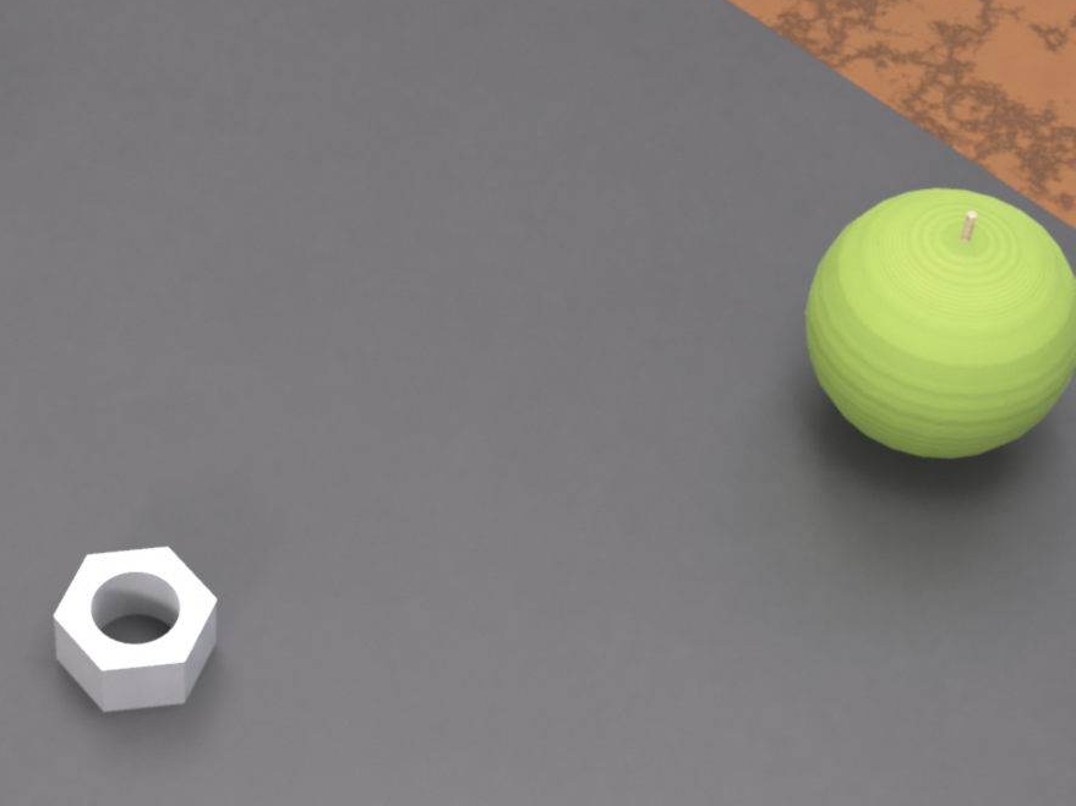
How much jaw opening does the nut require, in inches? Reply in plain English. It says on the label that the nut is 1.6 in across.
The width across the nut works out to 1.6 in.
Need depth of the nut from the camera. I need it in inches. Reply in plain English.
The camera is separated from the nut by 33.8 in.
